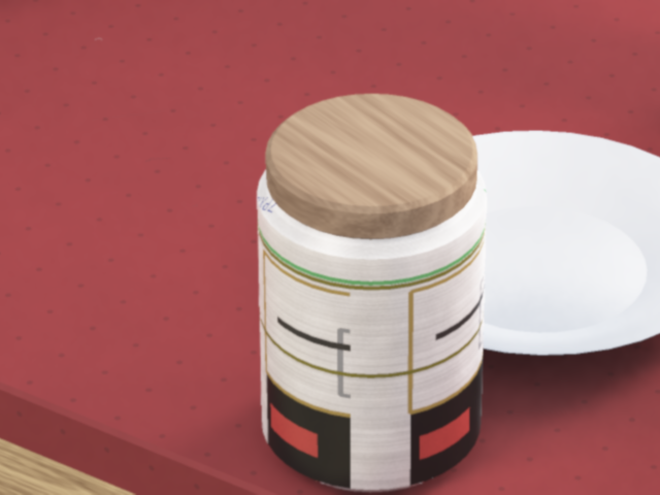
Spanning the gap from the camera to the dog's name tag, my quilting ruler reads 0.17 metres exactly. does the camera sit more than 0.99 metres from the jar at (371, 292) Yes.
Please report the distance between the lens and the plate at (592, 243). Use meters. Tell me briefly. It's roughly 1.55 metres from the lens.
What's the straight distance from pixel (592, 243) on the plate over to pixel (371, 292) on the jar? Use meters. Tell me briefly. Around 0.21 metres.
